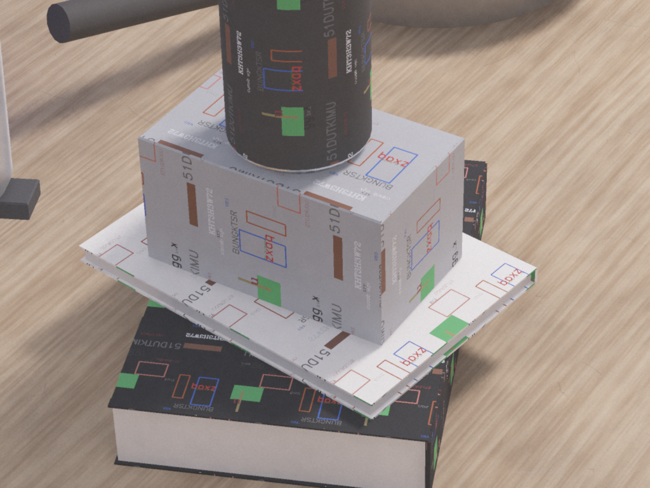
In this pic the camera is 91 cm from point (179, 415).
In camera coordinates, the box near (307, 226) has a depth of 91.1 cm.
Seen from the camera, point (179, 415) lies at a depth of 91 cm.
